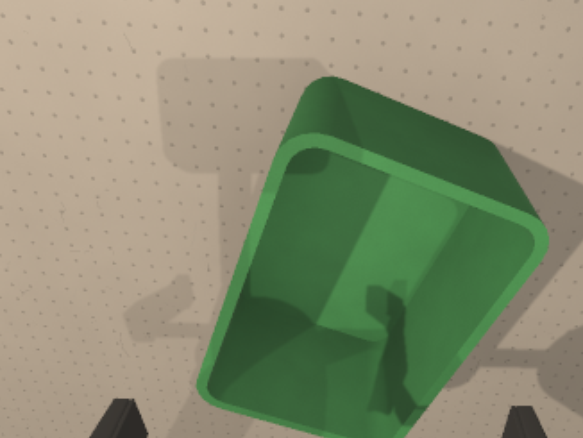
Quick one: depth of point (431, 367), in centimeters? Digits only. 20
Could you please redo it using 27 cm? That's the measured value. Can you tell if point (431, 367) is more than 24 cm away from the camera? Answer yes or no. Yes
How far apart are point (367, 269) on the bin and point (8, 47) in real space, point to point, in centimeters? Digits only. 26
